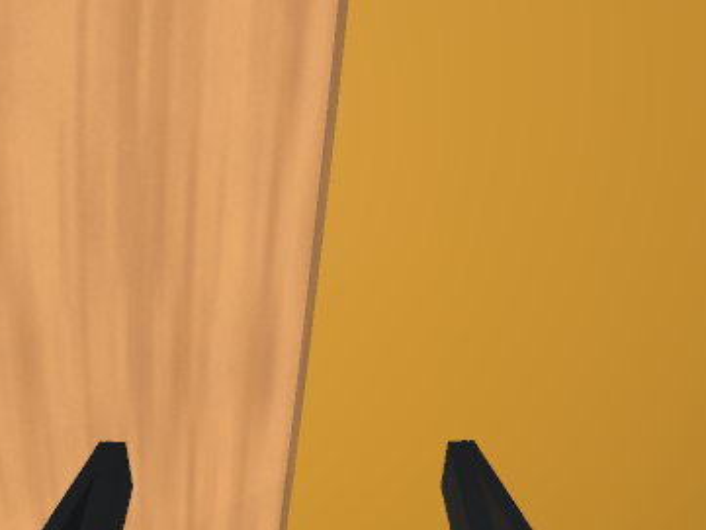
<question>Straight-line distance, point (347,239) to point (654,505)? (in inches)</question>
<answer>34 inches</answer>
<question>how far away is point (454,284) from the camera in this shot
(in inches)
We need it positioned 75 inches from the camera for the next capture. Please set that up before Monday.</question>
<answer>44.8 inches</answer>
